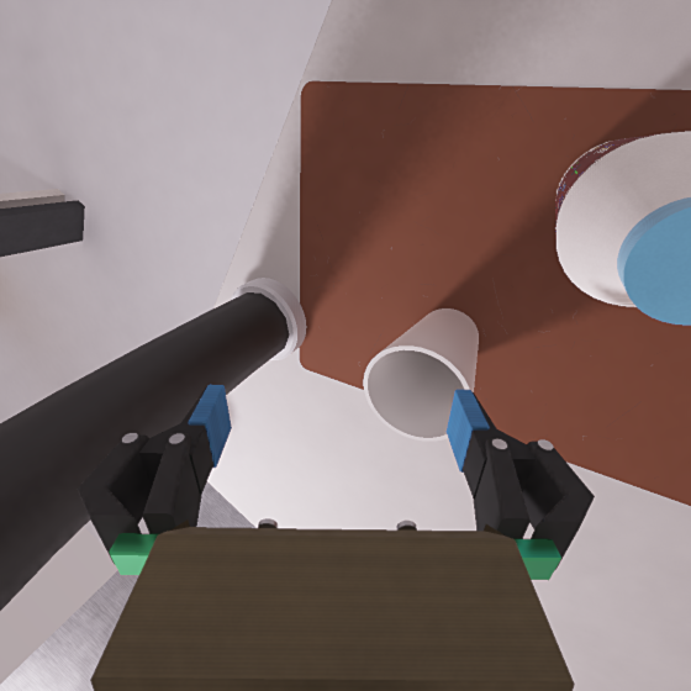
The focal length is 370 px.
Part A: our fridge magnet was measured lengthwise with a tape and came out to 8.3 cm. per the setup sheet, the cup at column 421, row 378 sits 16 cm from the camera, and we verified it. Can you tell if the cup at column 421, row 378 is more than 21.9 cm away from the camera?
no

